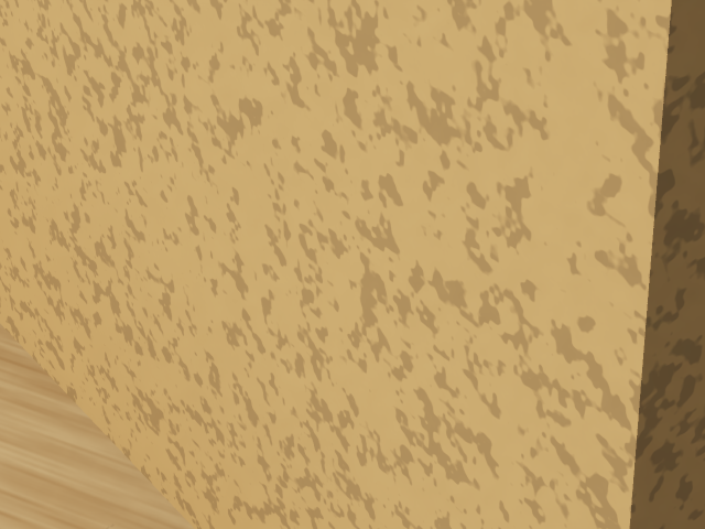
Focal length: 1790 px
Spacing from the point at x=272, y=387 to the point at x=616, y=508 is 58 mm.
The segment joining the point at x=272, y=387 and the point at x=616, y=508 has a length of 58 mm.
